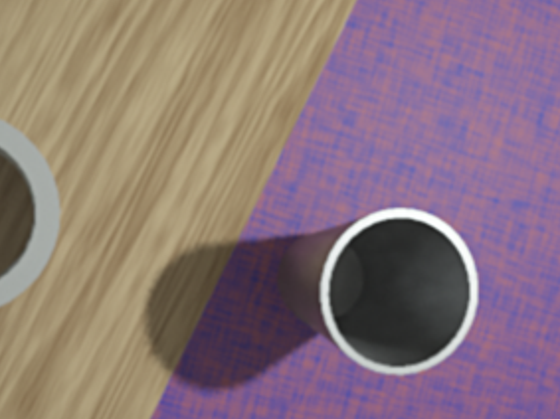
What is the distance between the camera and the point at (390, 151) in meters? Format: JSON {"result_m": 0.511}
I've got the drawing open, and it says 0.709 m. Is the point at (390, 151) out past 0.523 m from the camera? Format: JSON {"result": true}
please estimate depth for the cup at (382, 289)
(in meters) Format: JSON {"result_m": 0.667}
